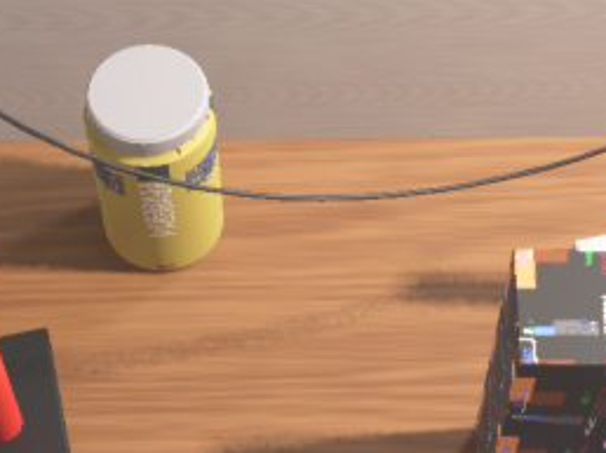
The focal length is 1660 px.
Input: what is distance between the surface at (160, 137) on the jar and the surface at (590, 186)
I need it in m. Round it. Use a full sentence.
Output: The vector from the surface at (160, 137) on the jar to the surface at (590, 186) has a length of 0.31 m.
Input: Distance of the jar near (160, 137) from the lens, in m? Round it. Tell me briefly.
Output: The jar near (160, 137) is at a depth of 0.93 m.
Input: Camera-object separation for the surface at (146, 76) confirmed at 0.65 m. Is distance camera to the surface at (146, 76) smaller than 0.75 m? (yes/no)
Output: yes
